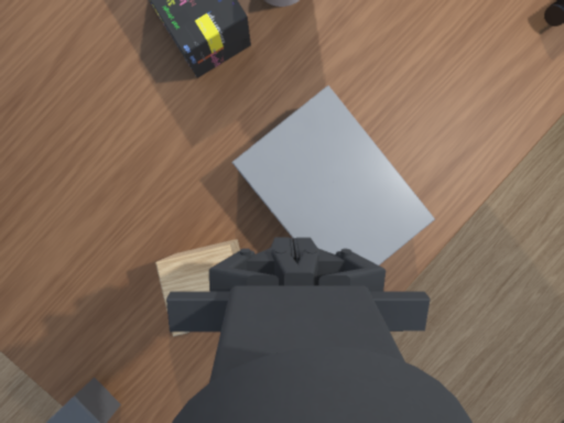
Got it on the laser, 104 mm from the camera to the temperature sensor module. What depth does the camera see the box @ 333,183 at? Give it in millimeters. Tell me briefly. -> The depth of the box @ 333,183 is 264 mm.
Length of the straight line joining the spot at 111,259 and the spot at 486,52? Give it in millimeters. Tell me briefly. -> As the crow flies, the spot at 111,259 to the spot at 486,52 is 385 mm.
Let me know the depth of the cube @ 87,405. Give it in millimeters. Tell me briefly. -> The z-distance from the camera to the cube @ 87,405 is 277 mm.
